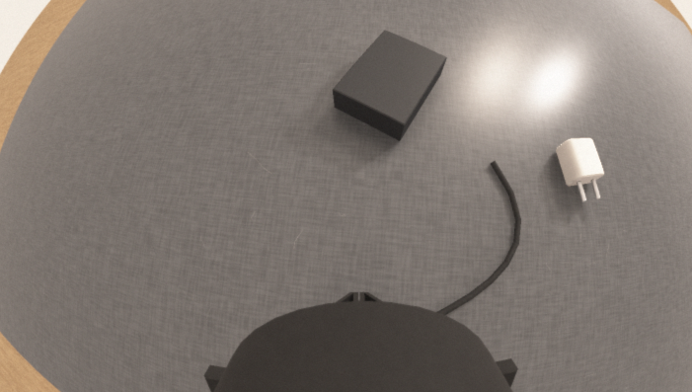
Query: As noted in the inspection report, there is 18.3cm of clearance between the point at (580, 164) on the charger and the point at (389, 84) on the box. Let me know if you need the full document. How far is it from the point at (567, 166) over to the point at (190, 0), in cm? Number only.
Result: 51.3
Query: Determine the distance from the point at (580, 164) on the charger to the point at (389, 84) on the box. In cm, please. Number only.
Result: 18.3
